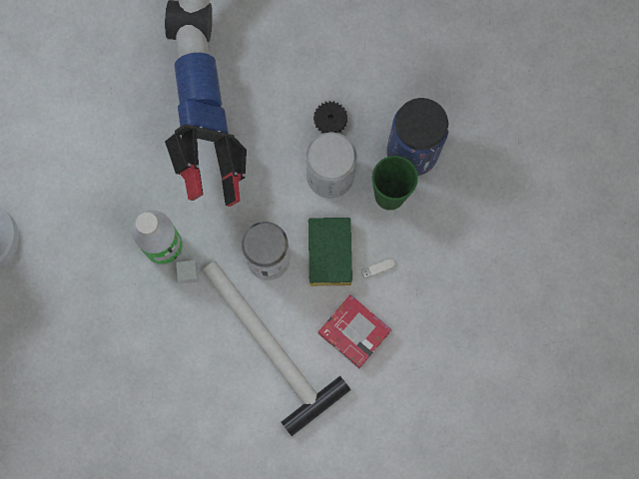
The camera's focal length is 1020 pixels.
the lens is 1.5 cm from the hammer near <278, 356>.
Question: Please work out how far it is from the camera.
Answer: That 1.5 cm doesn't fit this picture. I'd estimate 1.5 metres.

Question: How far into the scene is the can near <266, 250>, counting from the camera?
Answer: Somewhere near 1.43 metres.

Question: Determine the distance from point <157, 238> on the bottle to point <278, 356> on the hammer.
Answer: I get 0.25 metres.

